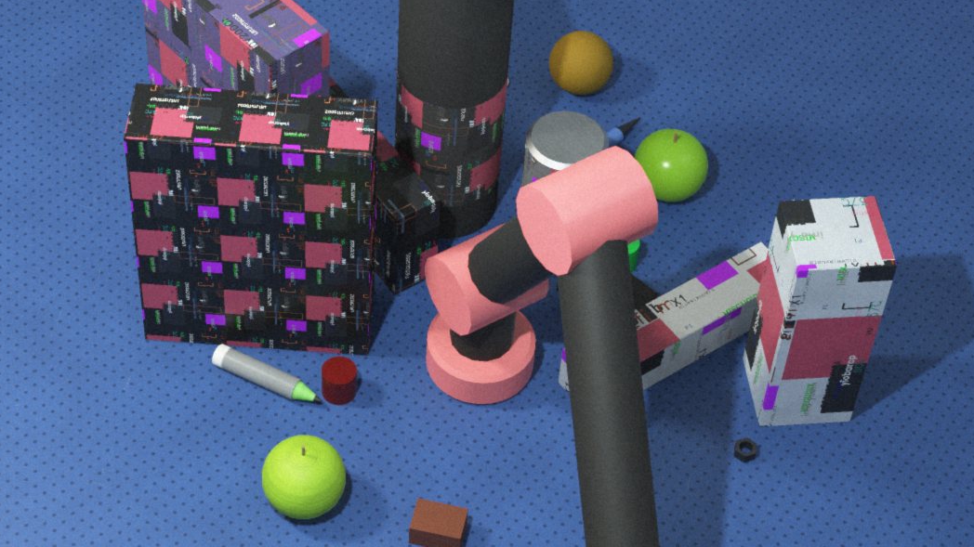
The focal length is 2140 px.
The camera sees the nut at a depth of 1.65 m.
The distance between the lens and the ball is 1.86 m.
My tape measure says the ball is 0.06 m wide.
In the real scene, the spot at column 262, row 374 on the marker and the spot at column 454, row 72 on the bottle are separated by 0.3 m, point to point.
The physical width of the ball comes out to 0.06 m.
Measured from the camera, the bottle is 1.79 m away.
